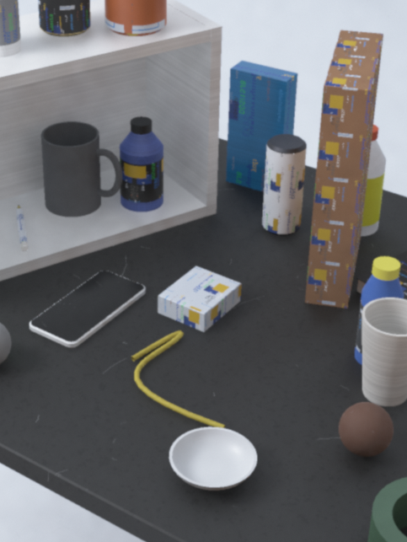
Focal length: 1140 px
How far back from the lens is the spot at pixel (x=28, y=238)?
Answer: 152.8 cm.
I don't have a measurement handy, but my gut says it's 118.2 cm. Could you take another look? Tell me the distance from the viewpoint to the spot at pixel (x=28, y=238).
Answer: 152.8 cm.
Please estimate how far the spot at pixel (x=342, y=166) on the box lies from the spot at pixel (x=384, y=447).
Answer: 33.8 cm.
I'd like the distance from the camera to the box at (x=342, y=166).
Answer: 133.2 cm.
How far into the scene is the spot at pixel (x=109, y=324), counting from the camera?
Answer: 139.8 cm.
